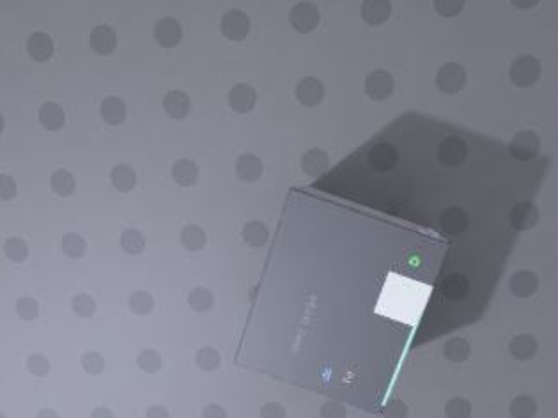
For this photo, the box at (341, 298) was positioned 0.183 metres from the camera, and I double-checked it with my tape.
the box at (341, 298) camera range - 0.183 metres
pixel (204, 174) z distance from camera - 0.253 metres
